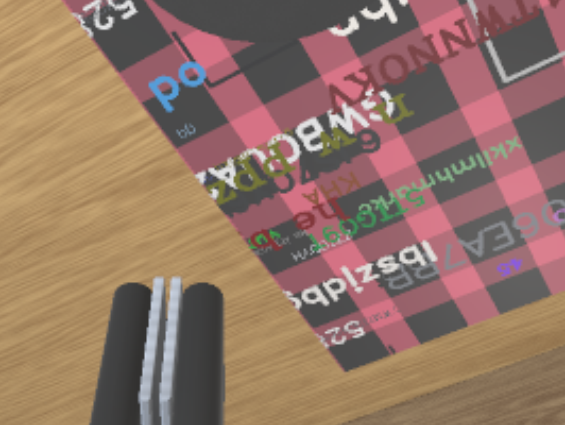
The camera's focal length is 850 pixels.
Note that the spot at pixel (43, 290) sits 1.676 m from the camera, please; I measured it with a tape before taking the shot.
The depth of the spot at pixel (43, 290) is 1.676 m.
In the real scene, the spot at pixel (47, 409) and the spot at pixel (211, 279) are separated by 0.555 m, point to point.
